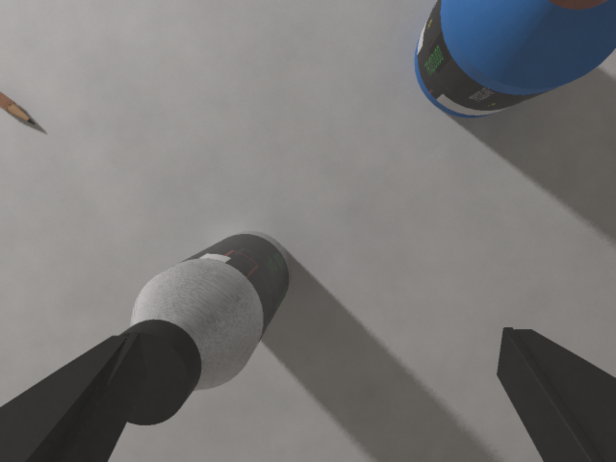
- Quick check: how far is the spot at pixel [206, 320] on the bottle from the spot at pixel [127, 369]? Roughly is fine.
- ~7cm
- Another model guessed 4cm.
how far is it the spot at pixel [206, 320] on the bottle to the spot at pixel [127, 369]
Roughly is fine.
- ~7cm
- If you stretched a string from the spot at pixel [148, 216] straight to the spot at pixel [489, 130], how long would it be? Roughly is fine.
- ~21cm
